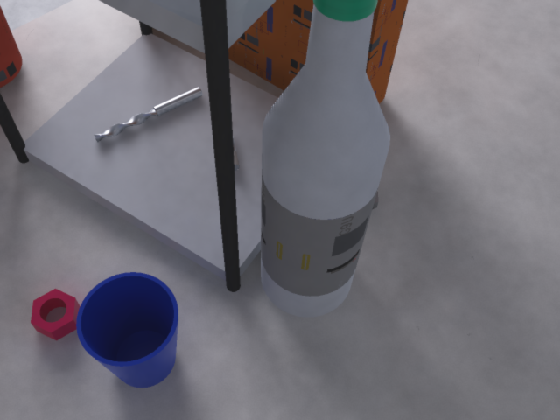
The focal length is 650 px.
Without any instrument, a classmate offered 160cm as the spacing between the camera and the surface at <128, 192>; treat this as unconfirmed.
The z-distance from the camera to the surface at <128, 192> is 56cm.
